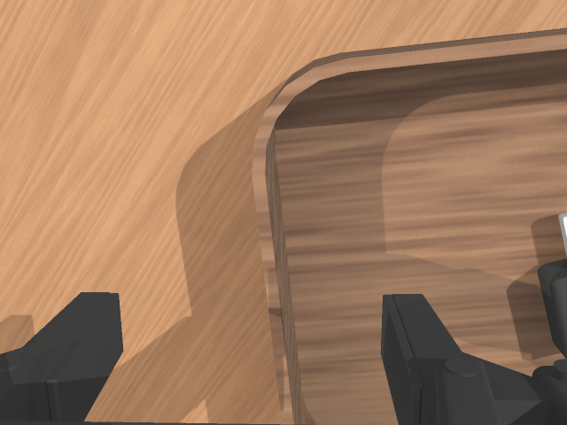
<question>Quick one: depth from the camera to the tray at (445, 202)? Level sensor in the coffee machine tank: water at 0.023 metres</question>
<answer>0.205 metres or so.</answer>
